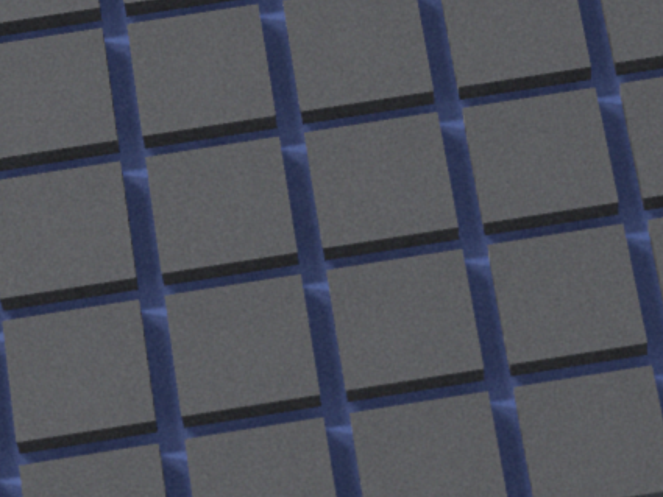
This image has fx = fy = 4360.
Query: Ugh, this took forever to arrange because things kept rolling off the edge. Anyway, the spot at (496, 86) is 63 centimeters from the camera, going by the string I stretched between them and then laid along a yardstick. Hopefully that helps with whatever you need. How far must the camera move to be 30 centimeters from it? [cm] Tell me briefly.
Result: It works out to 33 centimeters.
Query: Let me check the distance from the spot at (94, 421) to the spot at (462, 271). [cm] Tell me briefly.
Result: Between the spot at (94, 421) and the spot at (462, 271), the distance is 6 centimeters.
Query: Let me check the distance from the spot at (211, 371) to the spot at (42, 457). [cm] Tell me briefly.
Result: Taking depth into account, the spot at (211, 371) and the spot at (42, 457) are 3 centimeters apart.
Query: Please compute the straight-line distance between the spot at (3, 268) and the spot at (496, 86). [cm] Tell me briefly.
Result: Going straight from the spot at (3, 268) to the spot at (496, 86) covers 8 centimeters.
